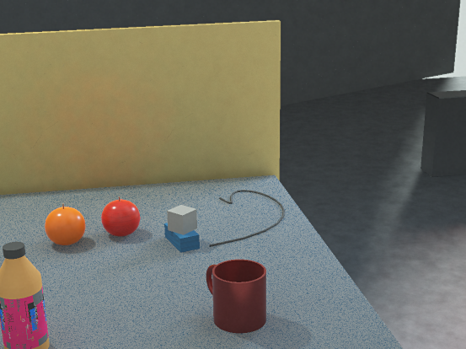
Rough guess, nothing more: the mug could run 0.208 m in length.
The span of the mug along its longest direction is 0.114 m.
